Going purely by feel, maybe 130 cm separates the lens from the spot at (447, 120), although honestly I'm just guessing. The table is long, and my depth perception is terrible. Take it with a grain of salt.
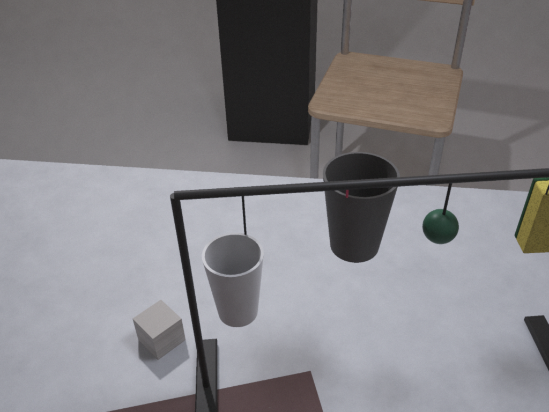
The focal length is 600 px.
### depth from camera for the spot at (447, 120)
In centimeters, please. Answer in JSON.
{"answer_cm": 177.2}

